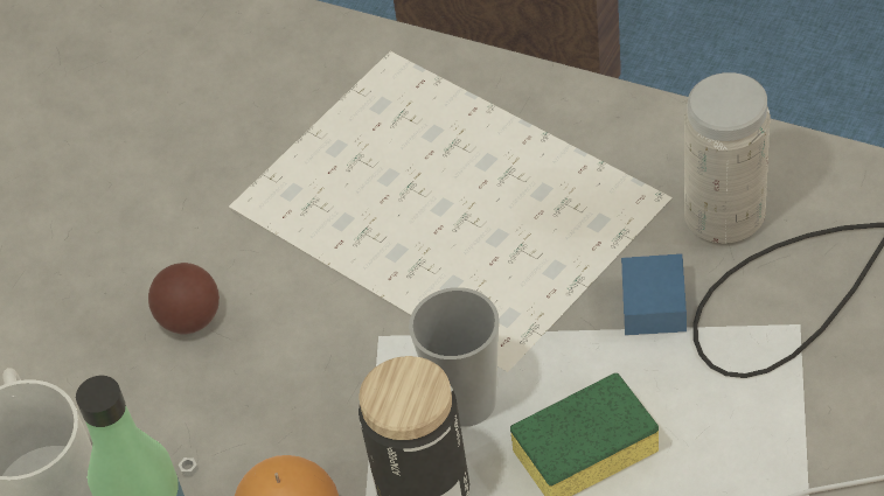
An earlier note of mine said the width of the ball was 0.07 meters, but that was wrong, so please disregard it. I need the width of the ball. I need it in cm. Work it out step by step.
Distance from the camera: about 164.6 cm
Endpoints: (148, 298), (218, 298)
Apparent span = 218 - 148 = 70 px
Focal length: about 2090 px
Physical span = distance from the camera * apparent span / focal length = 164.6 * 70 / 2090 = 5.5 cm
